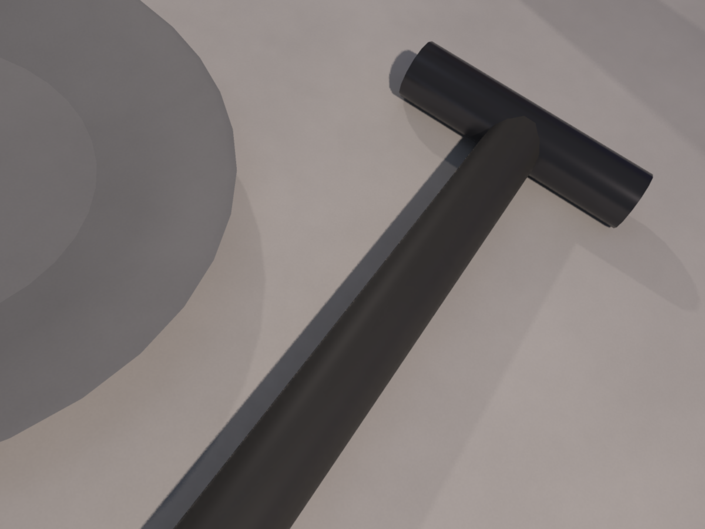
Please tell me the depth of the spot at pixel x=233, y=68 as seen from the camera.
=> around 11.9 inches
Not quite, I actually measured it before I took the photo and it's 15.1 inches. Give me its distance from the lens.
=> 15.1 inches
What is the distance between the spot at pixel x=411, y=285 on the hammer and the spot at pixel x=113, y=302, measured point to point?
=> around 4.7 inches
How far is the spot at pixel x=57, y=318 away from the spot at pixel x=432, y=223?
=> around 6.3 inches
